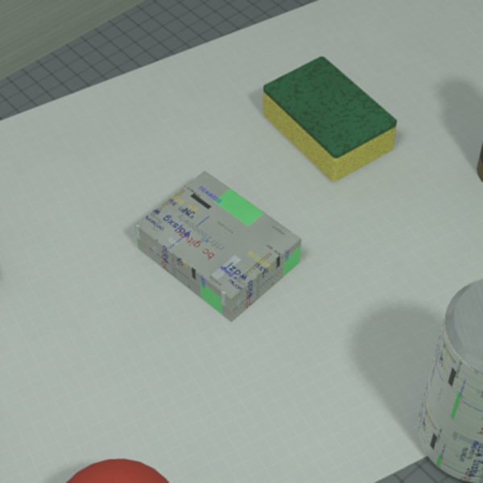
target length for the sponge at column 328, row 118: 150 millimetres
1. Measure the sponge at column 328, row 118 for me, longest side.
94 millimetres
